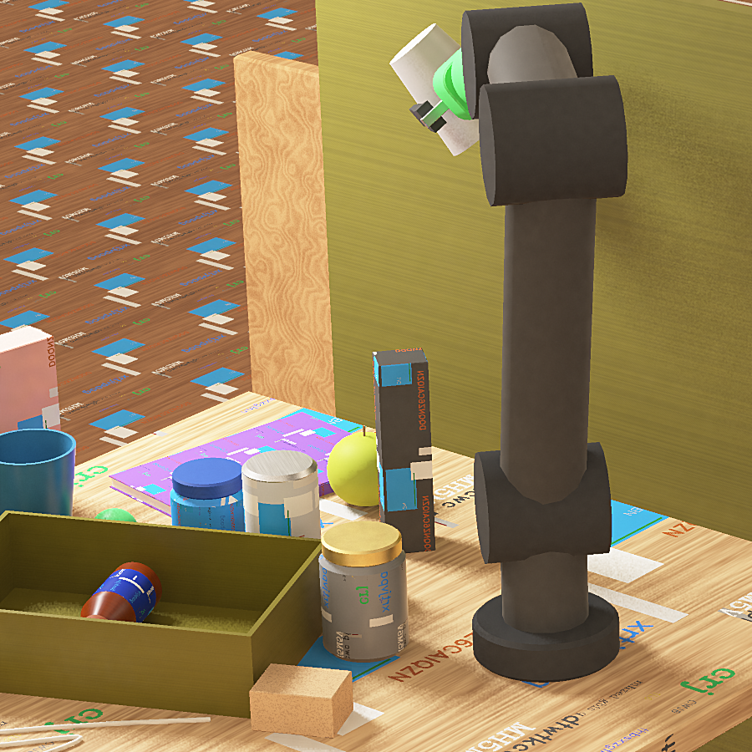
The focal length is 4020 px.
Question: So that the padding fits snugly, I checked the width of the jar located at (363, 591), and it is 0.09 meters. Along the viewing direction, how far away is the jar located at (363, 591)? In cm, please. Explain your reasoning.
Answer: True size ≈ 9.0 cm (your figure)
Opposite edges: (321, 593), (406, 589)
Size in the image = √((406 − 321)² + (593 − 589)²) = 85 px
Distance = focal length × true size ÷ size in the image = 4020 × 9.0 ÷ 85 = 425.6 cm
